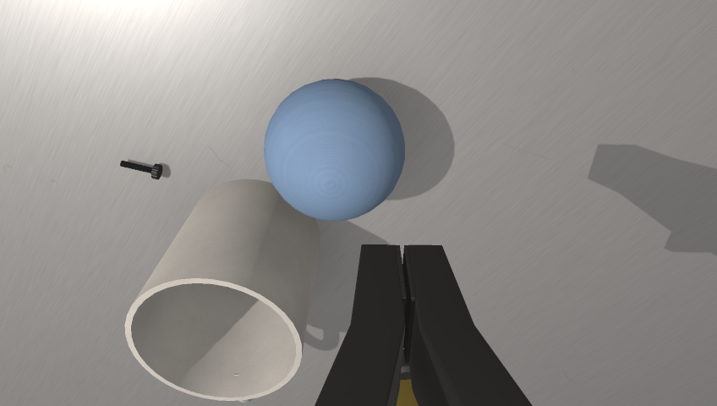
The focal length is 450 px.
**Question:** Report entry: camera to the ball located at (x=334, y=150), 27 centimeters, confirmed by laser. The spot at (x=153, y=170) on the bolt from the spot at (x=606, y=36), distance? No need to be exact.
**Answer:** 36 centimeters.

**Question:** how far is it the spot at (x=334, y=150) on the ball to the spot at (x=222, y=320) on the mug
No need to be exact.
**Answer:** 21 centimeters.

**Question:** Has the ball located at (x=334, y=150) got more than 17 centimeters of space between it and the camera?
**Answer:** Yes.

